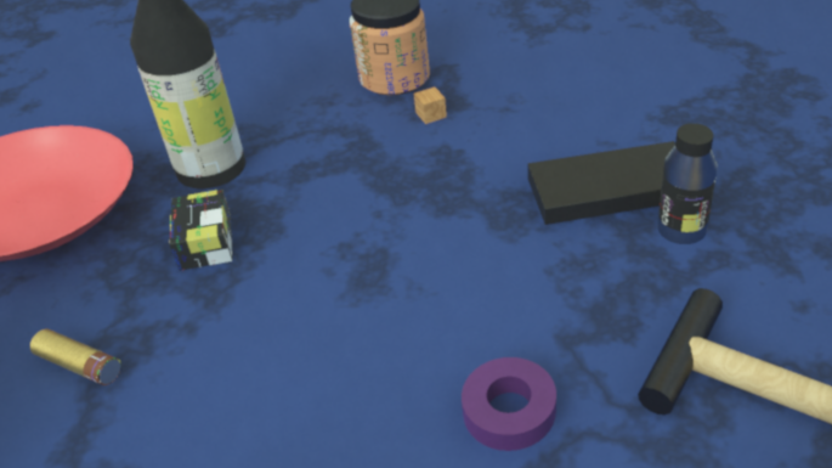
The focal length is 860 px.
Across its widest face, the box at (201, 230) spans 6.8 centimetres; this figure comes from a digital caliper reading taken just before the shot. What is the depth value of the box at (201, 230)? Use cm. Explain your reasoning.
Physical size: about 6.8 cm (from the question)
Edges: (170, 235), (230, 224)
Size in the image = sqrt((230 - 170)^2 + (235 - 224)^2) = 61 px
Distance = focal length * physical size / size in the image = 860 * 6.8 / 61 = 95.9 cm
